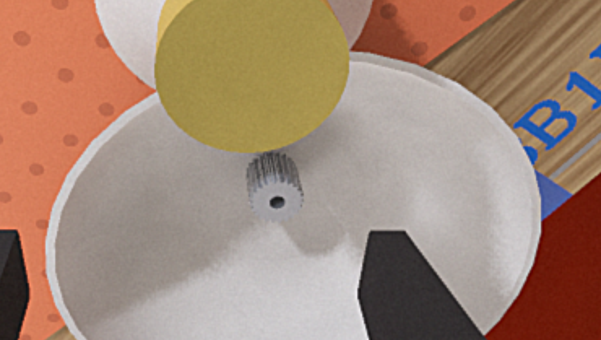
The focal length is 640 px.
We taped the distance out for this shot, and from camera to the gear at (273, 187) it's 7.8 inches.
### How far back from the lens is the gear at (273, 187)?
7.8 inches

